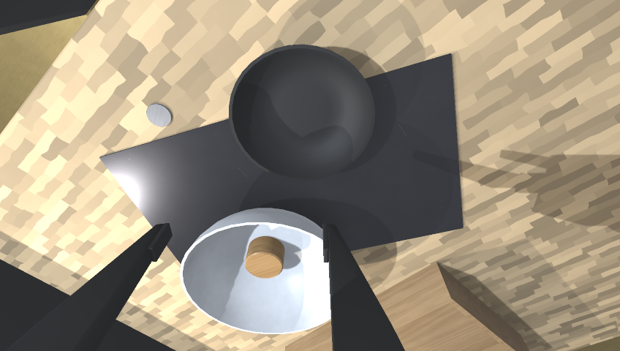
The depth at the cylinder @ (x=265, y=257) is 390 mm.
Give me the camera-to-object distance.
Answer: 390 mm
